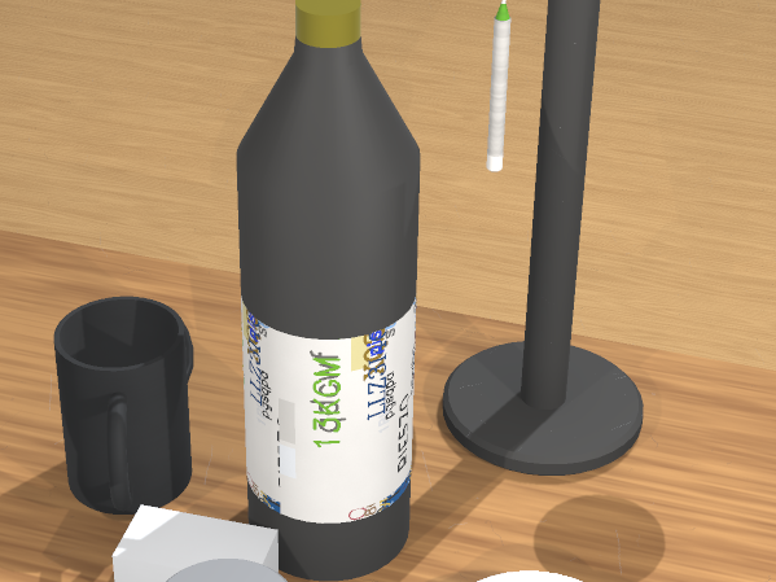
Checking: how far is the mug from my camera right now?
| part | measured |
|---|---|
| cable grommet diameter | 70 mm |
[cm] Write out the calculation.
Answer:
Physical span ≈ 6.7 cm
Opposite edges: (61, 409), (186, 402)
Apparent span = √((186 − 61)² + (409 − 402)²) = 125 px
Focal length ≈ 1680 px
Depth = focal length × physical span ÷ apparent span = 1680 × 6.7 ÷ 125 = 90.0 cm
